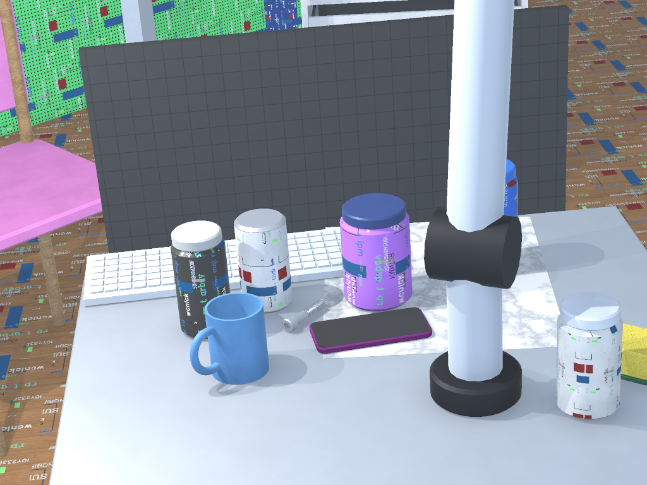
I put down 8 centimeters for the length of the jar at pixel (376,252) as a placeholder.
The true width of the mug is 9 centimeters.
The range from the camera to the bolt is 165 centimeters.
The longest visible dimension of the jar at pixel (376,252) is 15 centimeters.
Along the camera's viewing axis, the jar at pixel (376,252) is 163 centimeters out.
